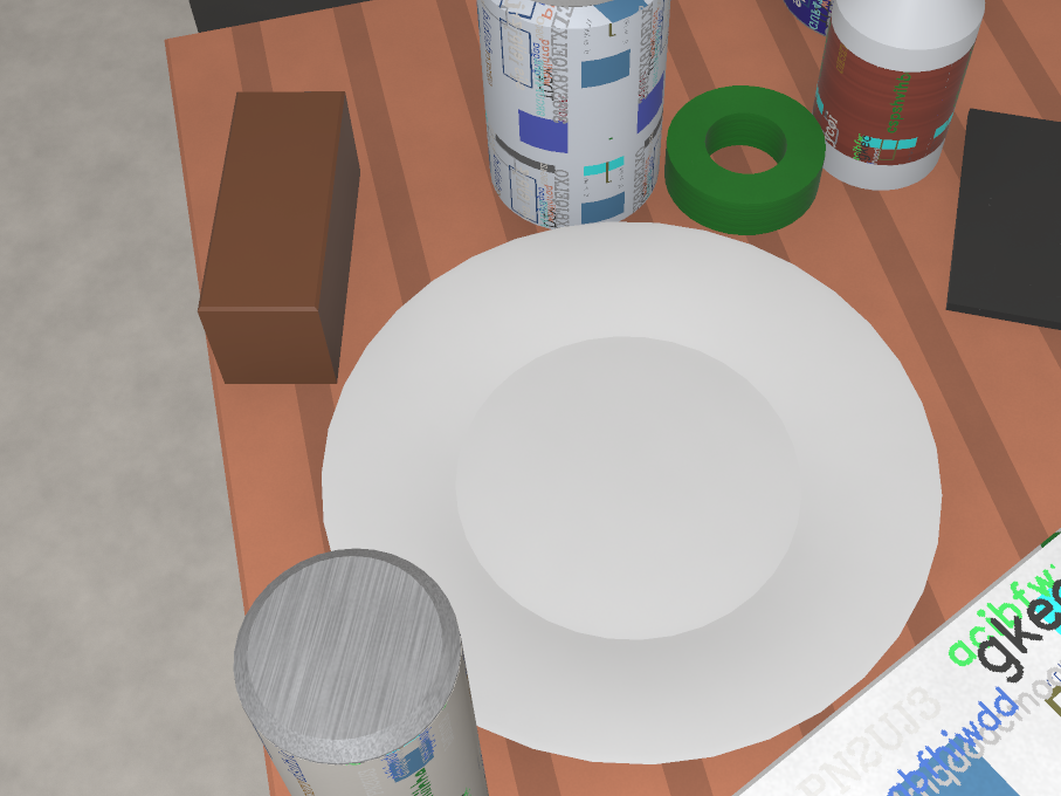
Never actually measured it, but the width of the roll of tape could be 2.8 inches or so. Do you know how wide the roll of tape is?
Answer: about 2.4 inches
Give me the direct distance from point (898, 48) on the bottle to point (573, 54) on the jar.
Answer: about 4.7 inches
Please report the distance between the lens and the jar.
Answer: about 19 inches
